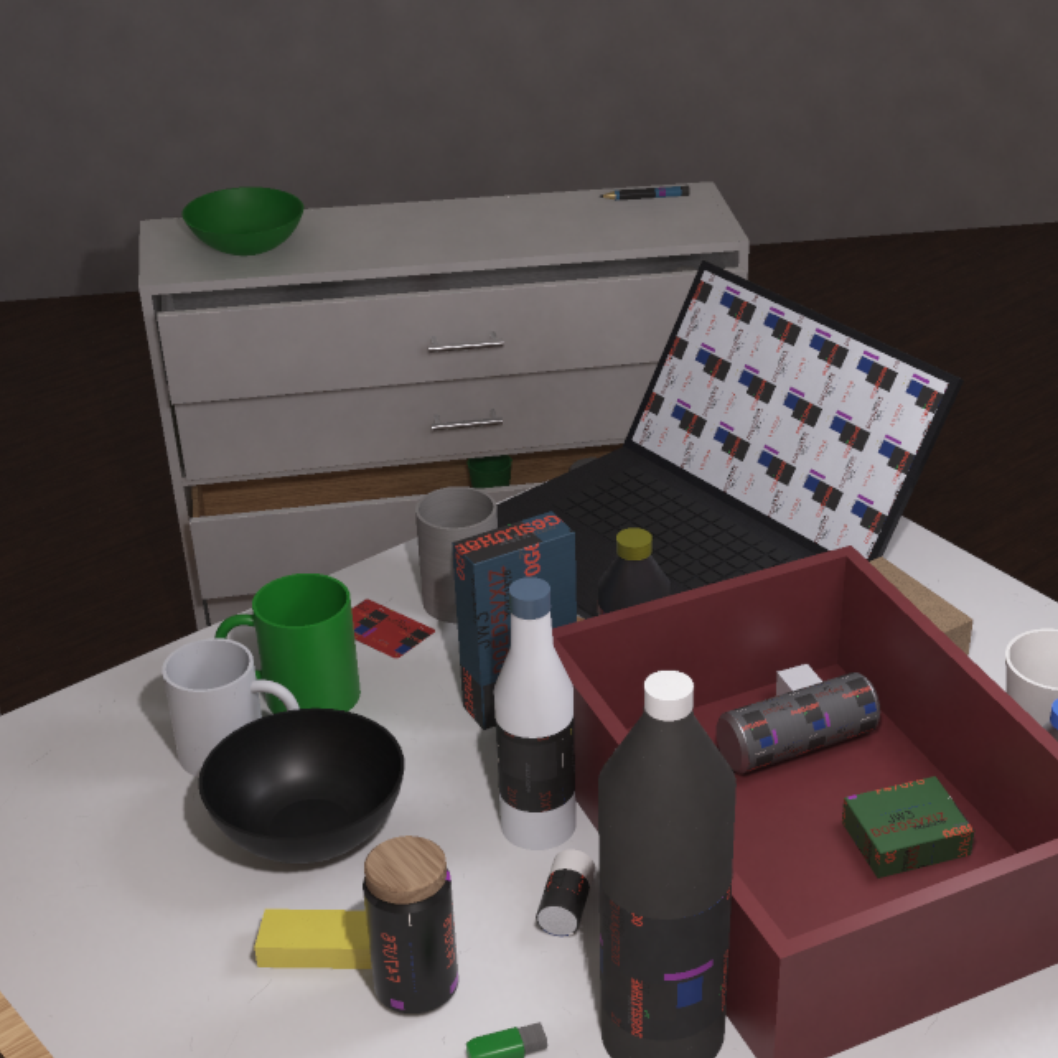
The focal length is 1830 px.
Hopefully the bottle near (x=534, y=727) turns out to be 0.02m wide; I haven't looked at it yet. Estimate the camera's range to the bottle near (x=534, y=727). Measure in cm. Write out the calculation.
Actual span ≈ 5.8 cm
Opposite edges: (495, 714), (572, 712)
Span in the image = √((572 - 495)² + (714 - 712)²) = 77 px
Distance from the camera = focal length · actual span / span in the image = 1830 · 5.8 / 77 = 137.8 cm
